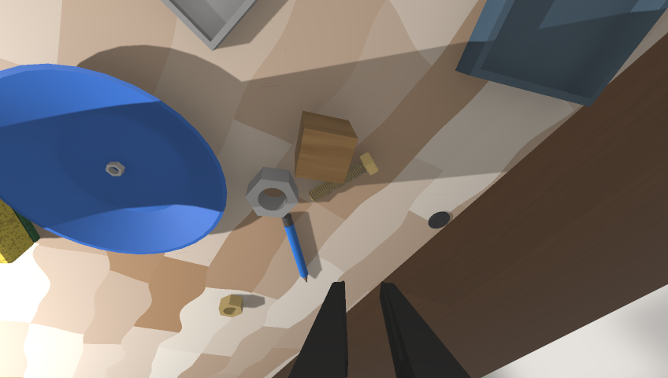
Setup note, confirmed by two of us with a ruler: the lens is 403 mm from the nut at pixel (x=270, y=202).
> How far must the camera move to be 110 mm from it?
293 mm
